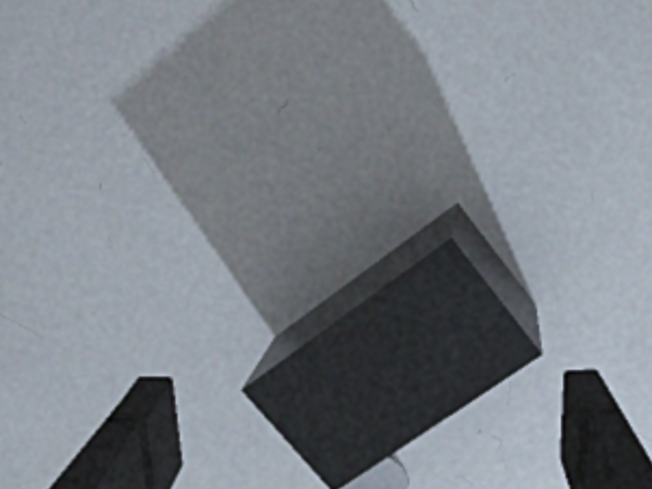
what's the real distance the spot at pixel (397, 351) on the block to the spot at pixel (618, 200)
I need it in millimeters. From the spot at pixel (397, 351) on the block to the spot at pixel (618, 200) it is 76 millimeters.
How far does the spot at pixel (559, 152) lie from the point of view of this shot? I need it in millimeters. Along the camera's viewing axis, the spot at pixel (559, 152) is 235 millimeters out.
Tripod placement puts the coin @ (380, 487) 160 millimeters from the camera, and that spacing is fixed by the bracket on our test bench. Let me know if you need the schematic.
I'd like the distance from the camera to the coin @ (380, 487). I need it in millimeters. The distance from the camera to the coin @ (380, 487) is 160 millimeters.
